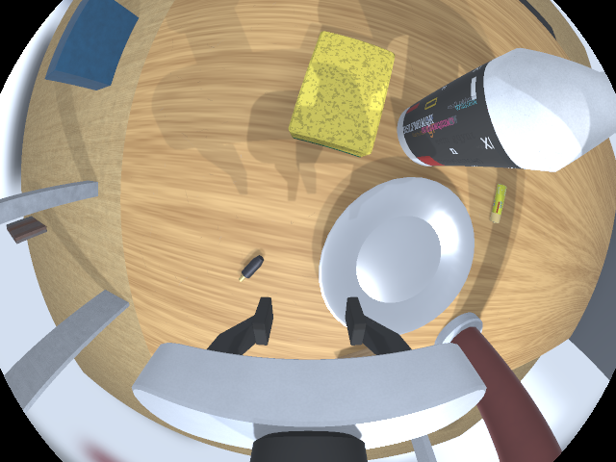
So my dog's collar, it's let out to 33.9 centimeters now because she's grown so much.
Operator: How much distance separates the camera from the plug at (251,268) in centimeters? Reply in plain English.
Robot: The plug at (251,268) is at a depth of 21 centimeters.
